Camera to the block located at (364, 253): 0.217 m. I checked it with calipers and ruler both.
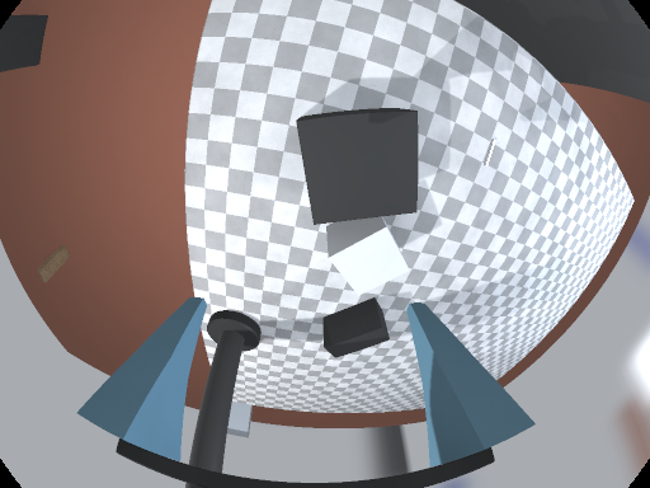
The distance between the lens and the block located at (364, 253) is 0.217 m.
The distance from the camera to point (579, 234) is 0.285 m.
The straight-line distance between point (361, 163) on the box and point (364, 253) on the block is 0.083 m.
